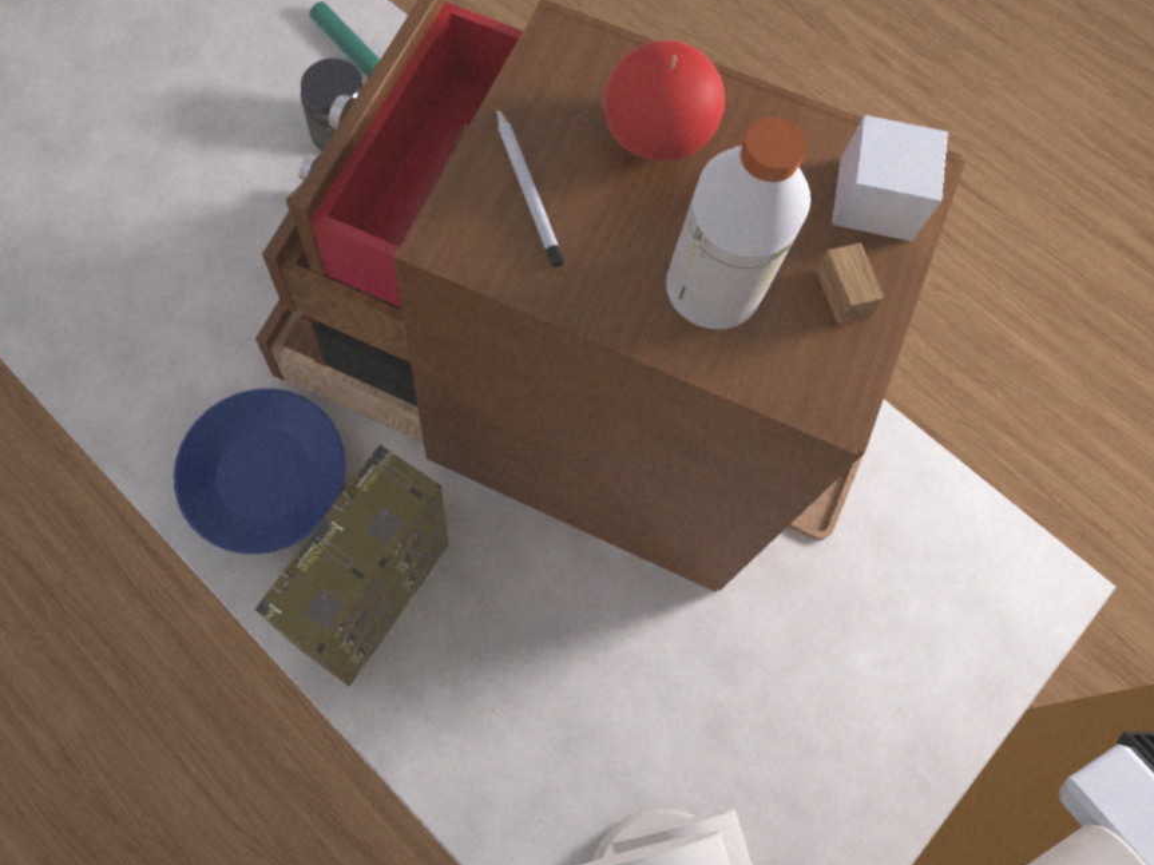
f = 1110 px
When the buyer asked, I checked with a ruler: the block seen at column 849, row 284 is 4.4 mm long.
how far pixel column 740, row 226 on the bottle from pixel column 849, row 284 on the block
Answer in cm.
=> approximately 12.6 centimetres
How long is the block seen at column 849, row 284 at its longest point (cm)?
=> Roughly 4.4 centimetres. The 4.4 mm figure must have the wrong number or unit.
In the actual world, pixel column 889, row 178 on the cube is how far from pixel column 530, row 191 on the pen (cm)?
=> approximately 21.9 centimetres
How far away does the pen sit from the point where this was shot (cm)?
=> approximately 70.9 centimetres
